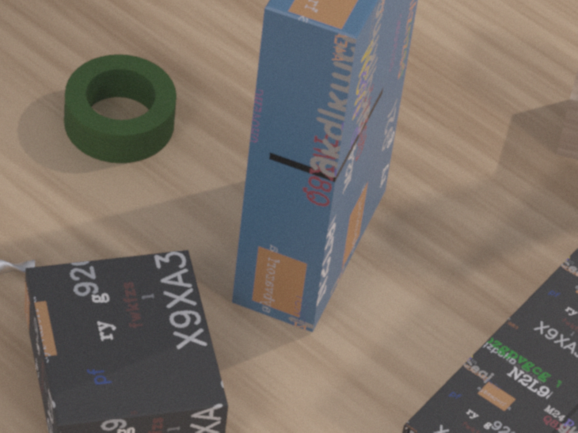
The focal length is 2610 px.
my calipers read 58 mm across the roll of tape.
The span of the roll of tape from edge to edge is 58 mm.
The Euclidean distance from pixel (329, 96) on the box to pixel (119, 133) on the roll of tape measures 203 mm.
